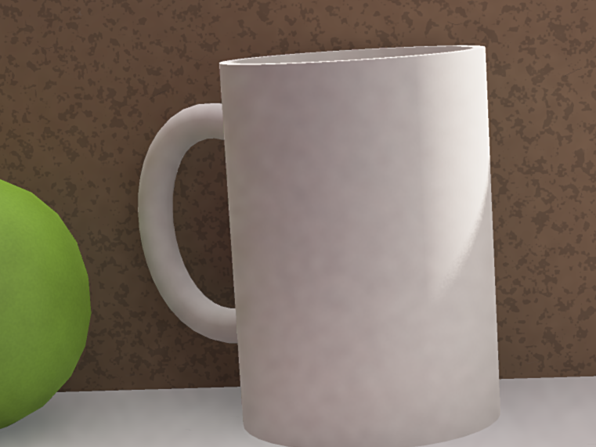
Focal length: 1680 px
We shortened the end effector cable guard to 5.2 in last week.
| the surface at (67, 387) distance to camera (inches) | 20 |
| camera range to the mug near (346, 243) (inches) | 16 |
